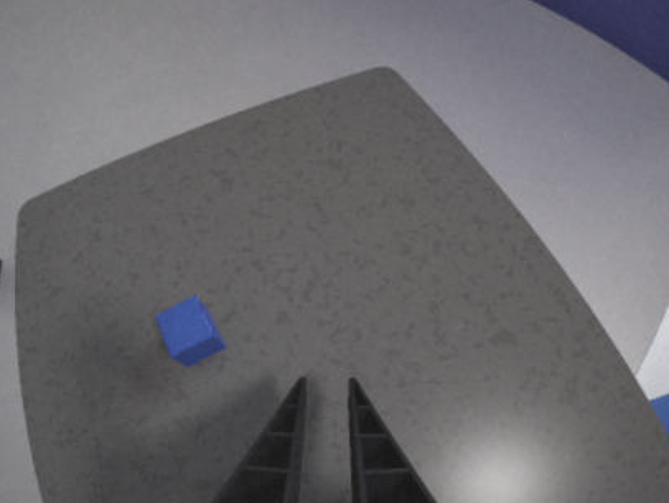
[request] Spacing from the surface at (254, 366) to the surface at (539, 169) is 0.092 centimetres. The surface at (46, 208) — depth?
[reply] around 24.9 centimetres
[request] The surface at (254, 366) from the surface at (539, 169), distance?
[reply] 0.092 centimetres can't be right. It looks like about 22.1 centimetres.
